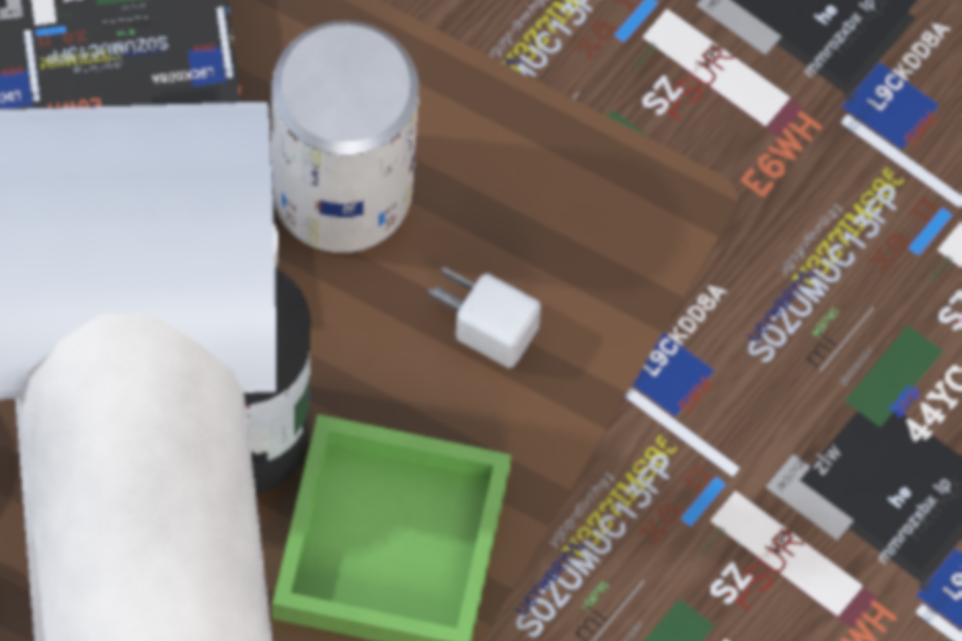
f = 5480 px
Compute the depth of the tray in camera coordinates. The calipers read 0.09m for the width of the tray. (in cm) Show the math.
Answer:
True size ~ 9.0 cm (given)
Edge pixels: (295, 516), (488, 557)
Apparent size = sqrt((488 - 295)**2 + (557 - 516)**2) = 197 px
Distance from the camera = focal length * true size / apparent size = 5480 * 9.0 / 197 = 250.4 cm
